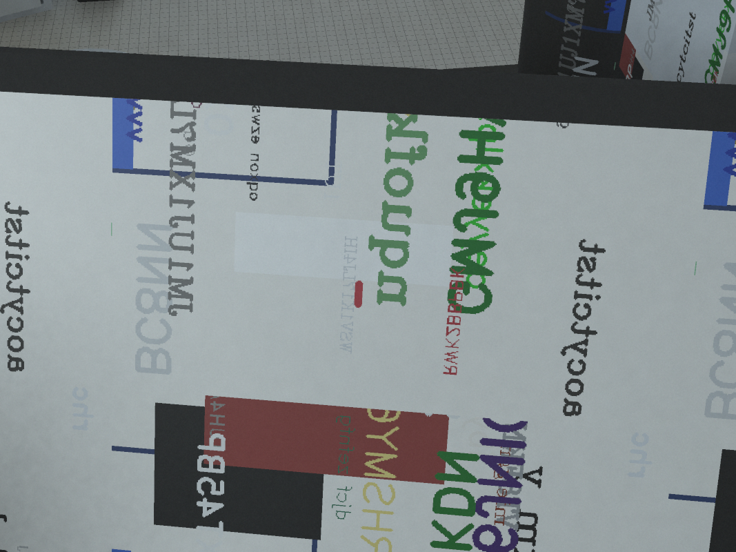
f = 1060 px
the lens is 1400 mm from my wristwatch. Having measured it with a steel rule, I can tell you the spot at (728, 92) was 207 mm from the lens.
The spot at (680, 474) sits 223 mm from the camera.
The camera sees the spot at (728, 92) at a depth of 207 mm.
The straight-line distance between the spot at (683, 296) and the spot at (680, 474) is 38 mm.
